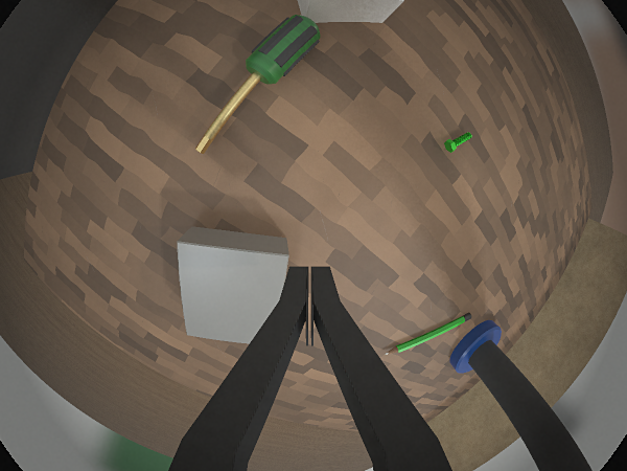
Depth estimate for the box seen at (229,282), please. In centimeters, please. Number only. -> 13.3
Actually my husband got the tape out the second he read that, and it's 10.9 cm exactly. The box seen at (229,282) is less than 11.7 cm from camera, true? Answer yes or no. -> yes
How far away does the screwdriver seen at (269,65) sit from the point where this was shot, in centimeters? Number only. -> 8.3
